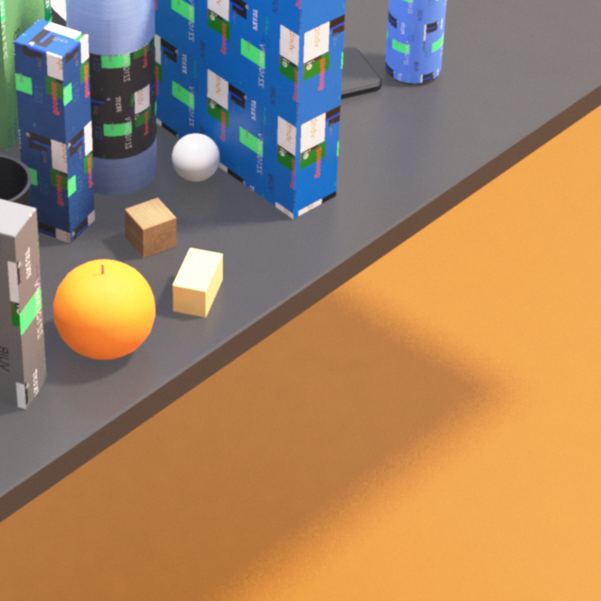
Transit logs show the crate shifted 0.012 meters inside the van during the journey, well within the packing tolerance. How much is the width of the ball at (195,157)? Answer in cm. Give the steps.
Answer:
Depth ≈ 197.5 cm
Edges: (172, 157), (218, 157)
Apparent span = 218 − 172 = 46 px
Focal length ≈ 2230 px
True span = depth × apparent span ÷ focal length = 197.5 × 46 ÷ 2230 = 4.1 cm
